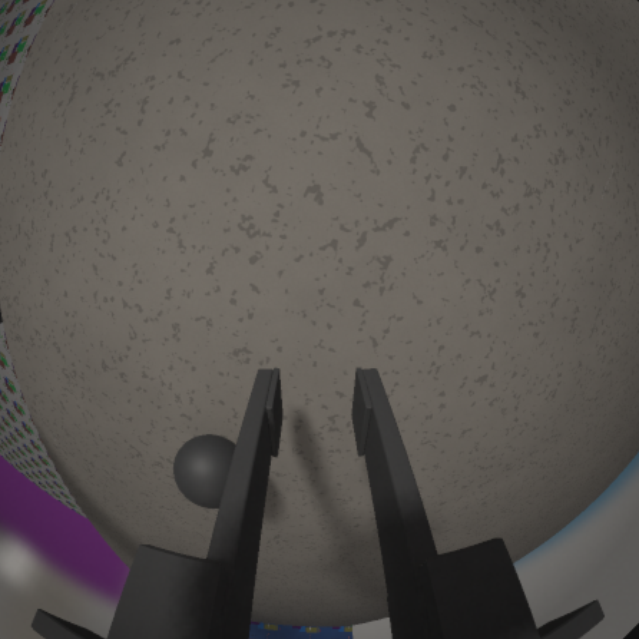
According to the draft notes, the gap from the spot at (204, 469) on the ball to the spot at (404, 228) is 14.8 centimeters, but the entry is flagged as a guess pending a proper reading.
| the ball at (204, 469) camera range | 10.5 centimeters |
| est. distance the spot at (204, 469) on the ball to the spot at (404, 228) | 13 centimeters |
